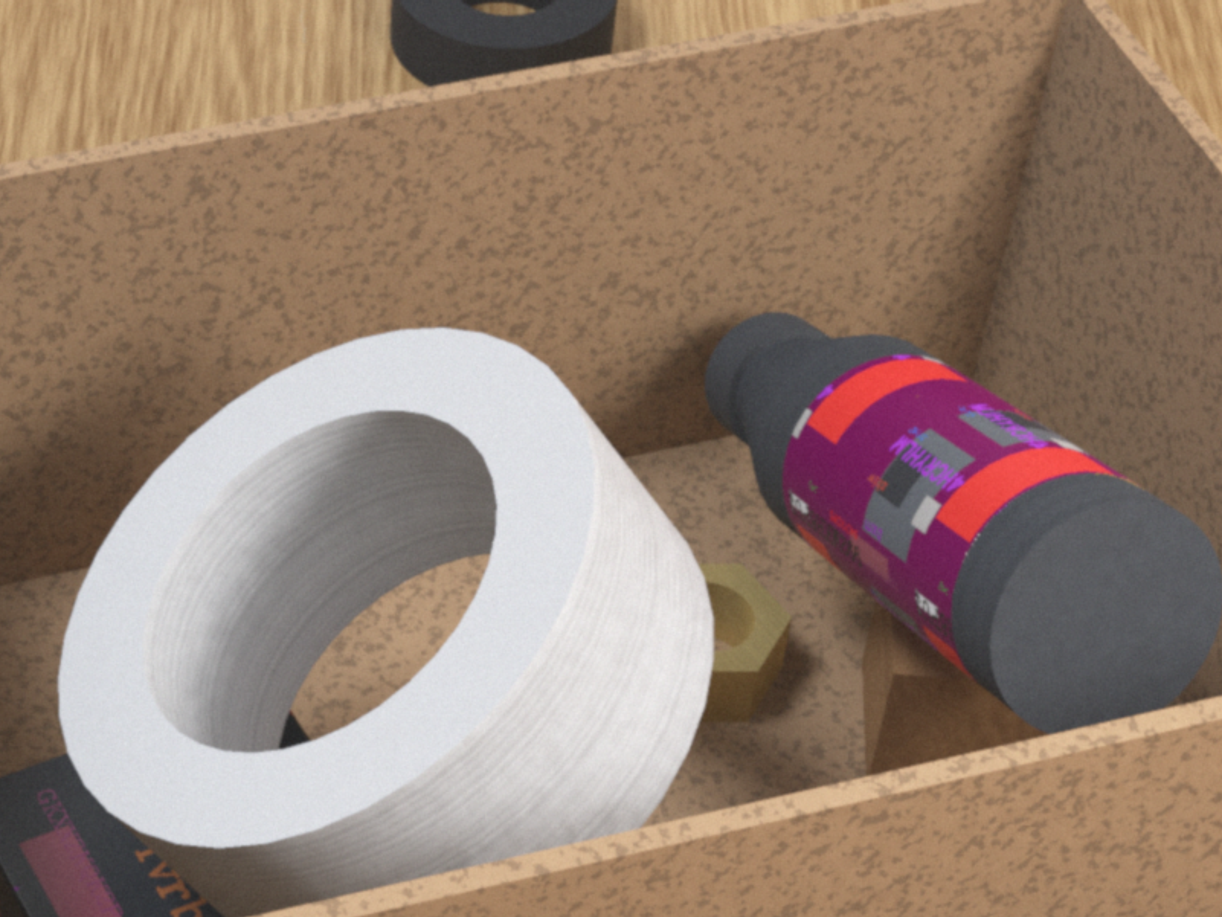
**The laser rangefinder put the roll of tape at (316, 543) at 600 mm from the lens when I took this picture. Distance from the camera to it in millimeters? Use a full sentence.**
Along the camera's viewing axis, the roll of tape at (316, 543) is 600 mm out.

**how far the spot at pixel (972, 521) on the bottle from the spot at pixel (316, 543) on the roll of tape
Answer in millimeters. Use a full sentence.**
Between the spot at pixel (972, 521) on the bottle and the spot at pixel (316, 543) on the roll of tape, the distance is 127 mm.

